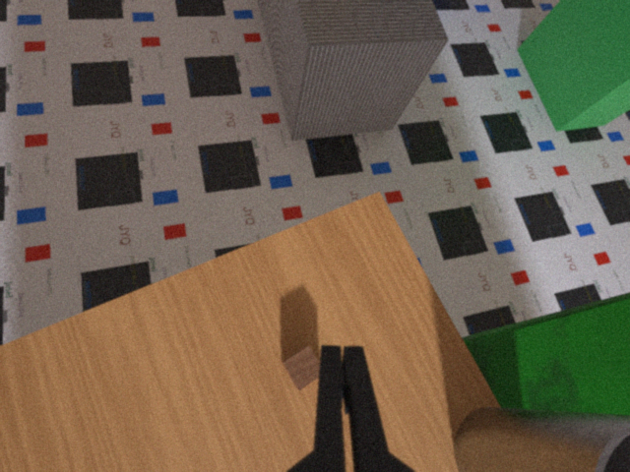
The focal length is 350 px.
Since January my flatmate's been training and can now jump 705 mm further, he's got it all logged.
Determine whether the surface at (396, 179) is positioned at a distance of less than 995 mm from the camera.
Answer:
No
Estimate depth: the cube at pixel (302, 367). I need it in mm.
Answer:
Looks like 199 mm.
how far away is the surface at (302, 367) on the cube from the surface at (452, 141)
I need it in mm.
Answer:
Roughly 1327 mm in a straight line.
